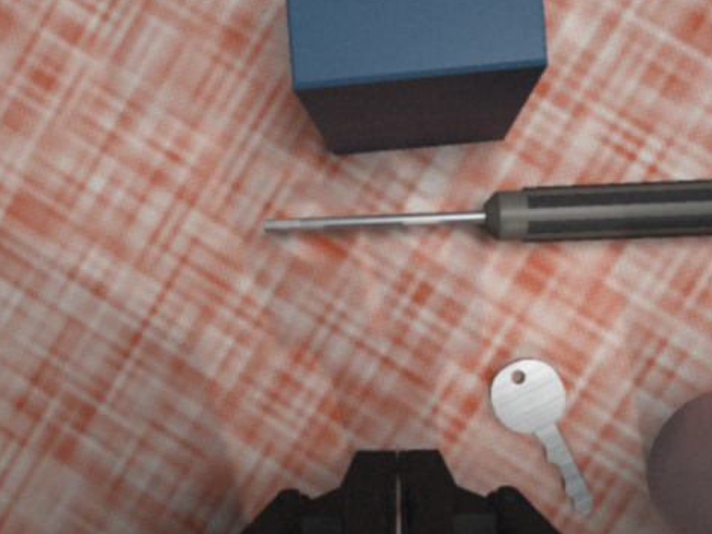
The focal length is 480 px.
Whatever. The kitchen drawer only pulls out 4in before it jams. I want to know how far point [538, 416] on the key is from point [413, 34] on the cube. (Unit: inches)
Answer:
3.8in
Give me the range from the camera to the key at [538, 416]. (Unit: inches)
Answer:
4.9in
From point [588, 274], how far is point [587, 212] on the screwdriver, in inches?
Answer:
0.8in
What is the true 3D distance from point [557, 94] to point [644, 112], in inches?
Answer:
0.9in
